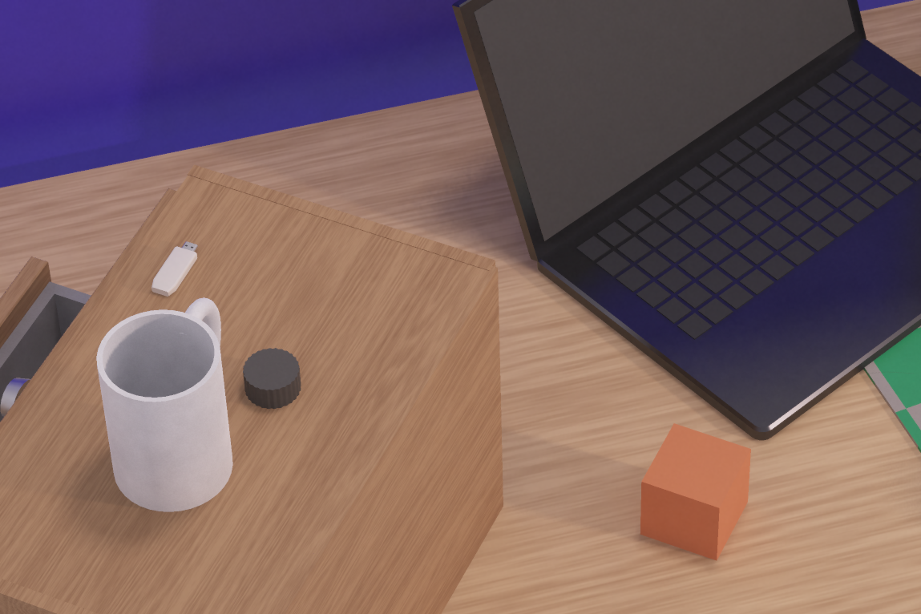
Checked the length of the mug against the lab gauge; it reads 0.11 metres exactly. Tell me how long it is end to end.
0.11 metres
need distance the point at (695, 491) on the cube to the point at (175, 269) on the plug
Approx. 0.35 metres
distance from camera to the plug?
Approx. 1.96 metres
